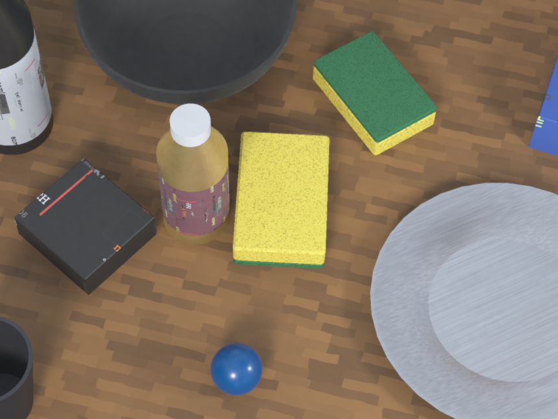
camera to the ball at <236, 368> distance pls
About 100 cm
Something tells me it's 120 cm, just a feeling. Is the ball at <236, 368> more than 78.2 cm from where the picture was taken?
Yes
